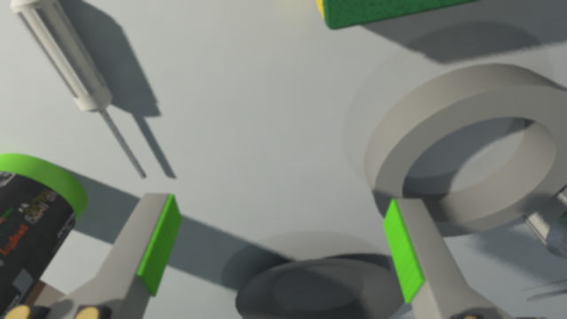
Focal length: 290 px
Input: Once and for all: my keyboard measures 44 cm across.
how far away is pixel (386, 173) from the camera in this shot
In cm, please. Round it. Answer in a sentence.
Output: I'd say 15 cm.
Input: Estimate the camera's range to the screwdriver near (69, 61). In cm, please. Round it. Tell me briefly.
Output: 12 cm from the camera.
